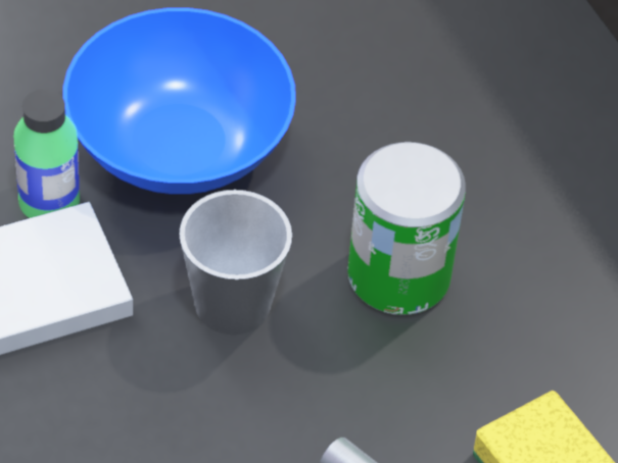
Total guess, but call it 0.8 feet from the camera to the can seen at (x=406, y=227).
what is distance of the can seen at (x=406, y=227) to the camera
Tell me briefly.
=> The can seen at (x=406, y=227) sits about 5.2 feet away.
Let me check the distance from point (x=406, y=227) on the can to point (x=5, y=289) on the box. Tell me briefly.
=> About 0.9 feet apart.
